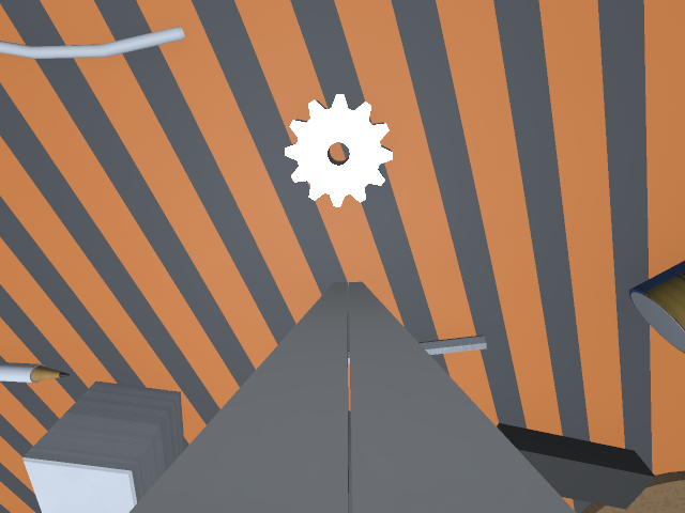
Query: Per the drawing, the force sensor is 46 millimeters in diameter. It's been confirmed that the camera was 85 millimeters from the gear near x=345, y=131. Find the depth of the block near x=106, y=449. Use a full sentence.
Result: Measured from the camera, the block near x=106, y=449 is 108 millimeters away.
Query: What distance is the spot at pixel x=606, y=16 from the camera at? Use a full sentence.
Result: The camera is separated from the spot at pixel x=606, y=16 by 81 millimeters.
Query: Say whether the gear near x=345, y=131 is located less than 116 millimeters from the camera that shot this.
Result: Yes.
